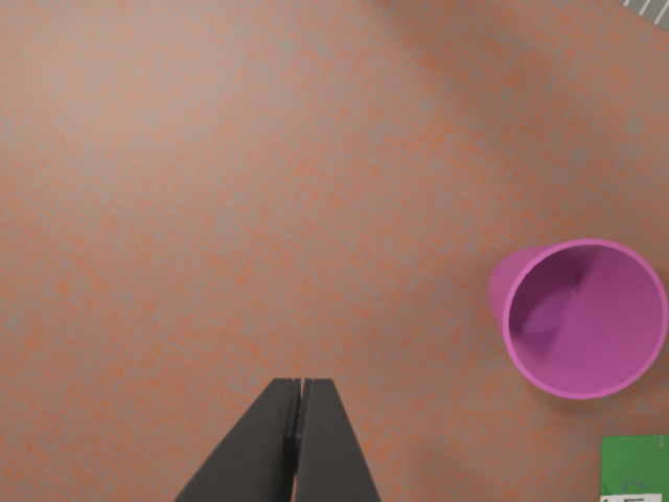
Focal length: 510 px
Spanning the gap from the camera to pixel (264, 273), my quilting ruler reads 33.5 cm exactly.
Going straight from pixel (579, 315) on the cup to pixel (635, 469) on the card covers 11.9 cm.
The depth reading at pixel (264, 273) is 33.5 cm.
